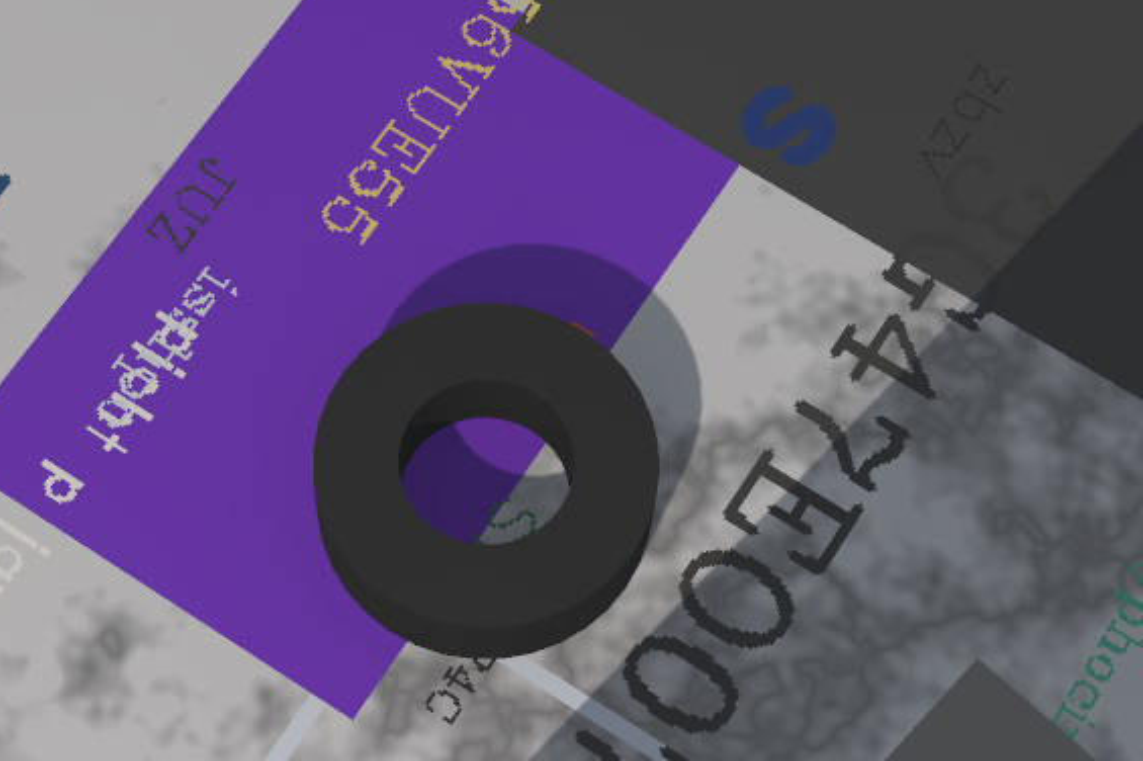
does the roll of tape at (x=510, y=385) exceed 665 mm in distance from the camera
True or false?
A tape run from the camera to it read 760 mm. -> true
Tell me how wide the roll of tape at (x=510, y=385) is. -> 84 mm
